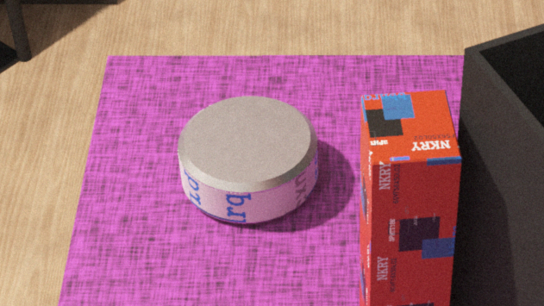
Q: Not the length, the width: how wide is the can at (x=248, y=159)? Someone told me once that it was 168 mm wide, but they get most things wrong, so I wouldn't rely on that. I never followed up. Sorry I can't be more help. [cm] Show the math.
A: Depth ≈ 77.9 cm
Edges: (180, 162), (317, 157)
Span in the image = √((317 - 180)² + (162 - 157)²) = 137 px
Focal length ≈ 1290 px
Real span = depth × span in the image / focal length = 77.9 × 137 / 1290 = 8.3 cm
